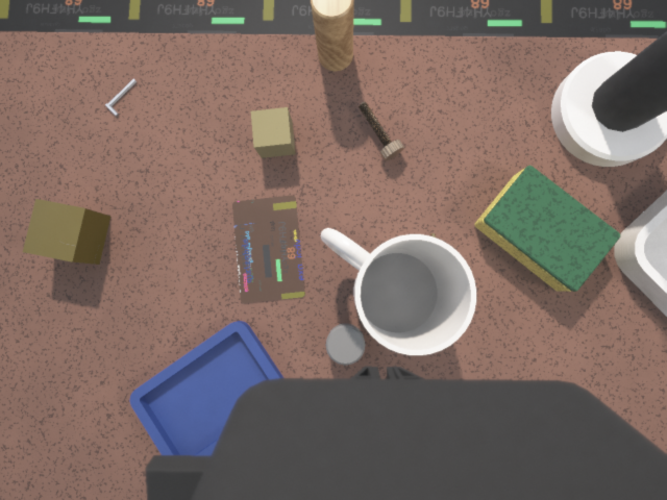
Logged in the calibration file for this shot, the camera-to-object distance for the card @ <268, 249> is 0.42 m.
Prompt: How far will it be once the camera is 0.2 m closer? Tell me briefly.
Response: That would be 0.22 m.

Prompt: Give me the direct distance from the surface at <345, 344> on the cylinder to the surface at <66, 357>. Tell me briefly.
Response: Straight line: 0.264 m.

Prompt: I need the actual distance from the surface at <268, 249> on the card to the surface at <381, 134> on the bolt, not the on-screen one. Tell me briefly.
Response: It comes to 0.149 m.

